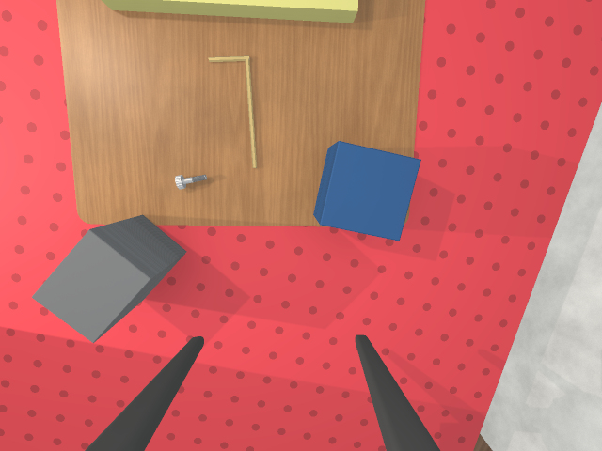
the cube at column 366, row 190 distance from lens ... 178 millimeters
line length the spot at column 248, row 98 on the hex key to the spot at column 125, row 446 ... 198 millimeters
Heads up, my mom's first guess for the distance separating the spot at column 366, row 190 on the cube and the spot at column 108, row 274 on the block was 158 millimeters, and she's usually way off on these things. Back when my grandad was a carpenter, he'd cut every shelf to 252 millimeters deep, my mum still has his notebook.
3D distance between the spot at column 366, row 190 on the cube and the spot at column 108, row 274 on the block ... 149 millimeters
